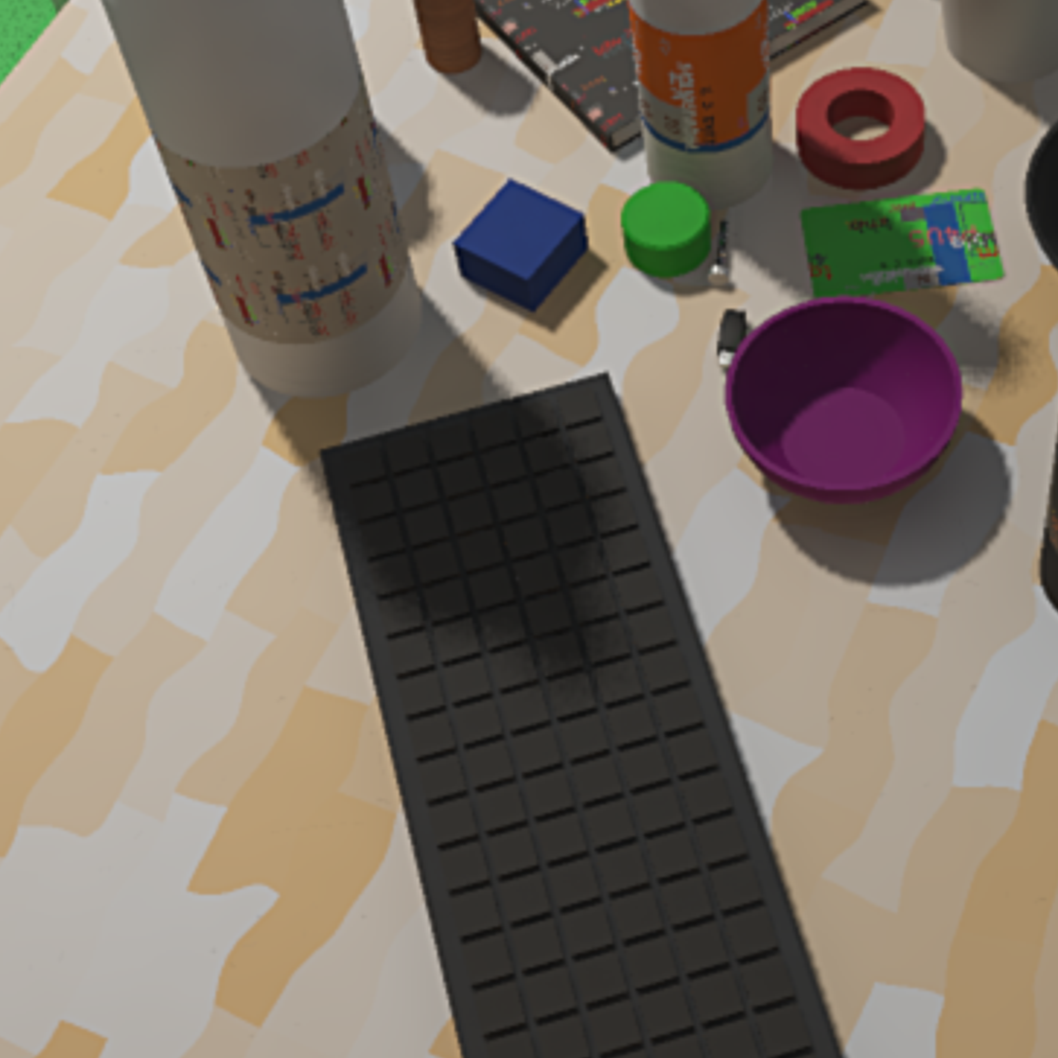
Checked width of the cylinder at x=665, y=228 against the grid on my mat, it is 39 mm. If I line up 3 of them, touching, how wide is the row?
117 mm
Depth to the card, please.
984 mm
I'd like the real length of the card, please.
84 mm
